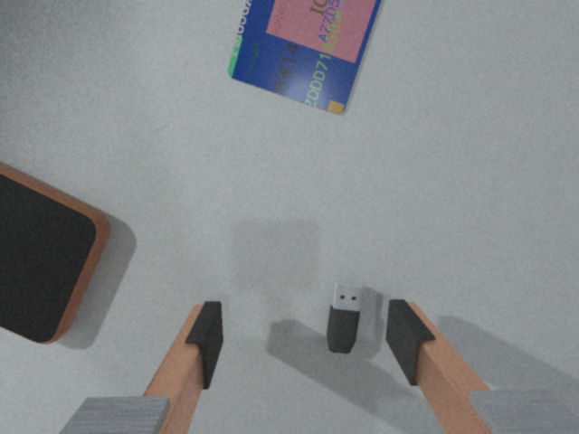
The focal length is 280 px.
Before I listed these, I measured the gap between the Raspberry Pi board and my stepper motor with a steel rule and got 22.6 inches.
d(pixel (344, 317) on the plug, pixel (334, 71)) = 4.3 inches
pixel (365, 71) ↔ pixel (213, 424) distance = 7.4 inches
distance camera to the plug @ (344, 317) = 5.1 inches
